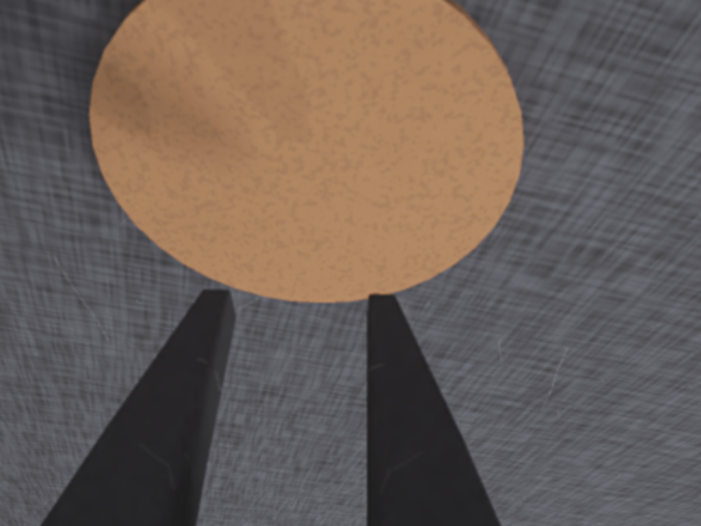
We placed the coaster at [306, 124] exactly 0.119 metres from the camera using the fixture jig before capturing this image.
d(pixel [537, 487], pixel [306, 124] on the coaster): 0.244 metres
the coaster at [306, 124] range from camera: 0.119 metres
